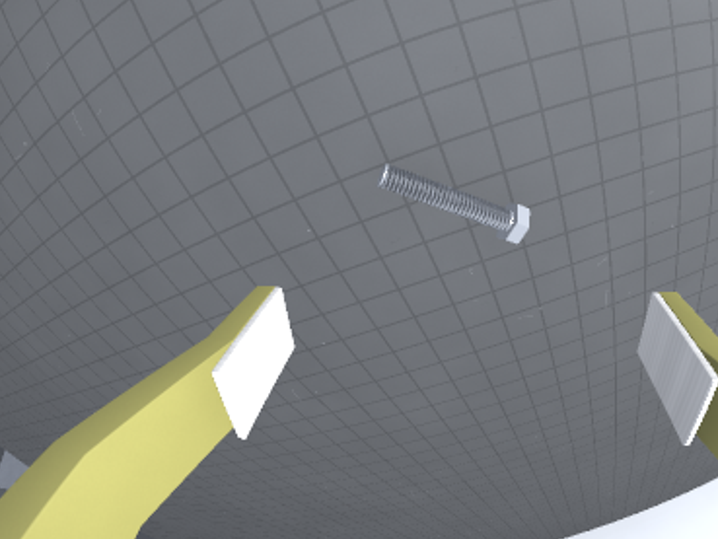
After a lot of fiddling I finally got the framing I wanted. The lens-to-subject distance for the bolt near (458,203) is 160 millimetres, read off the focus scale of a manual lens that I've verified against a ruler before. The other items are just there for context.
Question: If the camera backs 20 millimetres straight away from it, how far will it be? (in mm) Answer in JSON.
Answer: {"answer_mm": 180}

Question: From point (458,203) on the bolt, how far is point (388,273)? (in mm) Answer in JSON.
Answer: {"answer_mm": 53}

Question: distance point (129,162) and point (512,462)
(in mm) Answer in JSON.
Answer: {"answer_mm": 357}

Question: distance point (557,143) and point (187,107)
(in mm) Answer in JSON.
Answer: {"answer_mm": 146}

